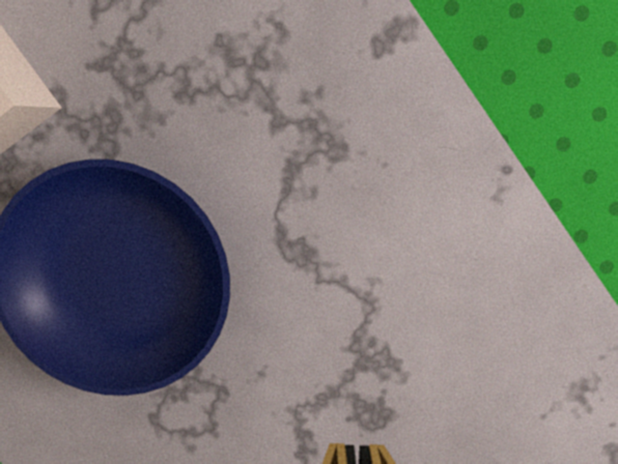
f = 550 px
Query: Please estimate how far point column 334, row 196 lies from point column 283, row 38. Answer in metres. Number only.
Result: 0.068
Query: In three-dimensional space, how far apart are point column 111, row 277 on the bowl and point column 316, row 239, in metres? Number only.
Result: 0.092
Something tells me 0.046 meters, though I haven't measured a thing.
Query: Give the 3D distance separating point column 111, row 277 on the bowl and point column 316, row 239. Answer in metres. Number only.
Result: 0.092
